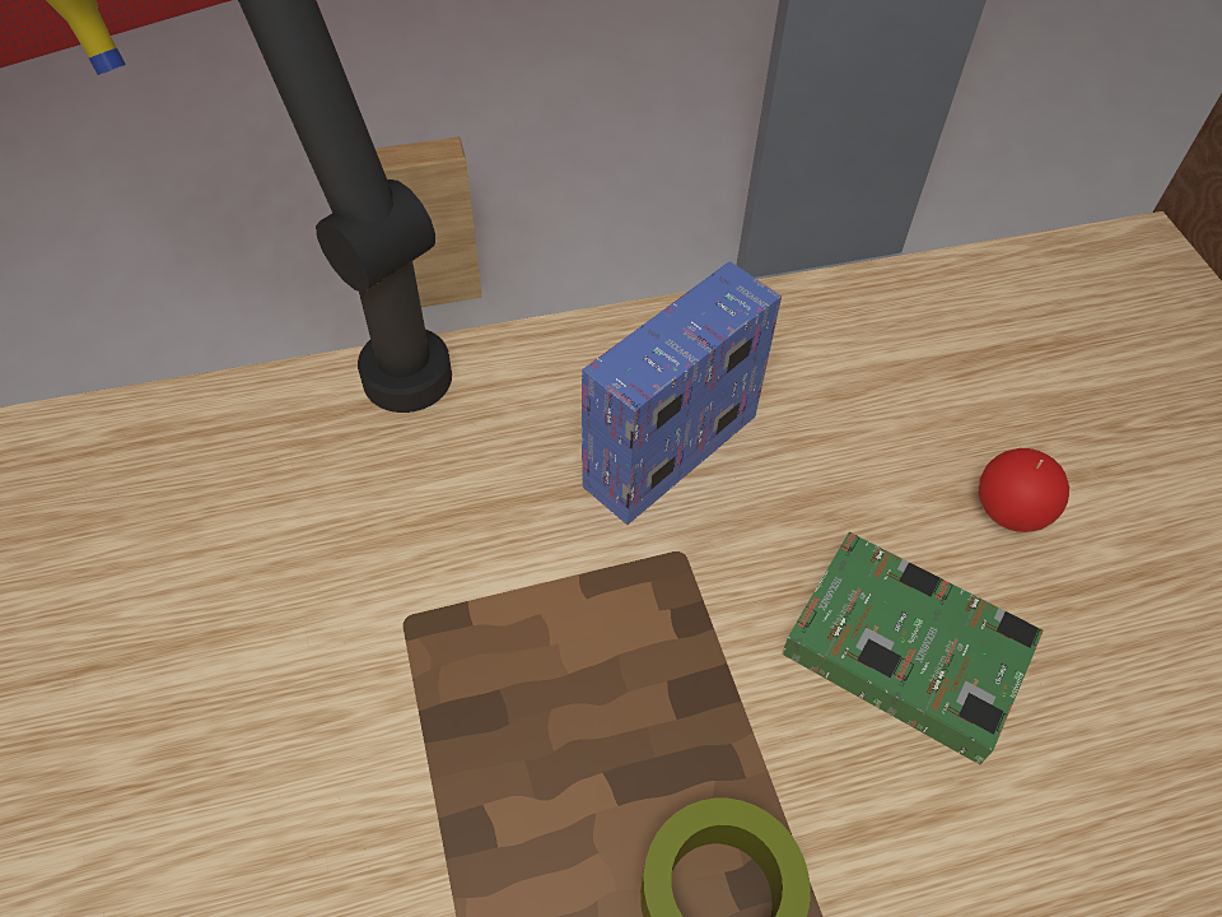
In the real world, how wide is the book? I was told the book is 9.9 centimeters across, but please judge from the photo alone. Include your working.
Depth ≈ 81.9 cm
Endpoints: (816, 589), (1014, 699)
Size in pixels = √((1014 − 816)² + (699 − 589)²) = 227 px
Focal length ≈ 1020 px
True size = depth × size in pixels ÷ focal length = 81.9 × 227 ÷ 1020 = 18.2 cm
